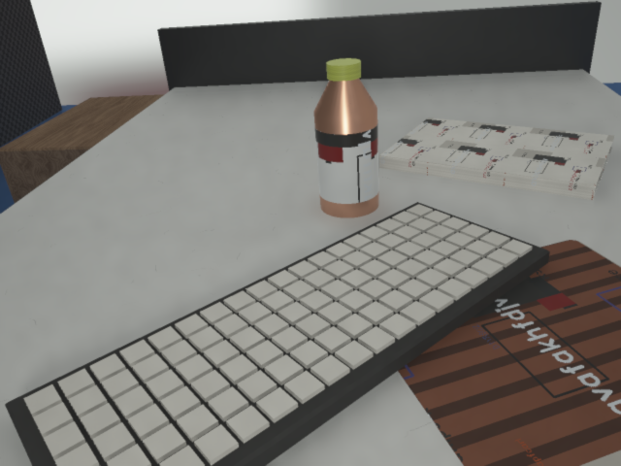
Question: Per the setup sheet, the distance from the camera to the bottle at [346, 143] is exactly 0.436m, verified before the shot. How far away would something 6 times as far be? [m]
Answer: 2.616 m

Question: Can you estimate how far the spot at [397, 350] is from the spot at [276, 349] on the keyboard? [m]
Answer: About 0.066 m

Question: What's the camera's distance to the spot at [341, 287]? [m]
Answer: About 0.348 m

